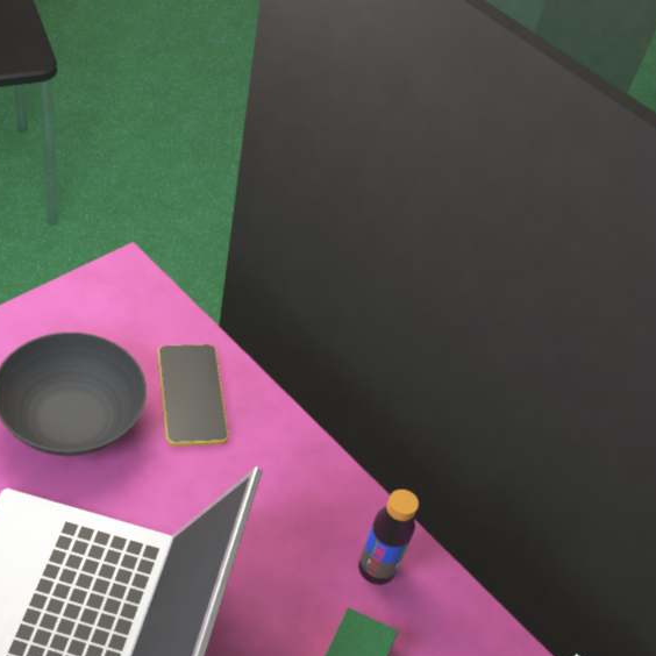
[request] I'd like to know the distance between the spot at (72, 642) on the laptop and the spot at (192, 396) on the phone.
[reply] About 36.1 cm
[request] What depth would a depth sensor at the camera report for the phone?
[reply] About 134.2 cm
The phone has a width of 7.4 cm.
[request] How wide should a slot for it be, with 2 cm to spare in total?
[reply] 9.4 cm
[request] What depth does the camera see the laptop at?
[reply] About 112.2 cm
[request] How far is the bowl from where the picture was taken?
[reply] About 133.2 cm
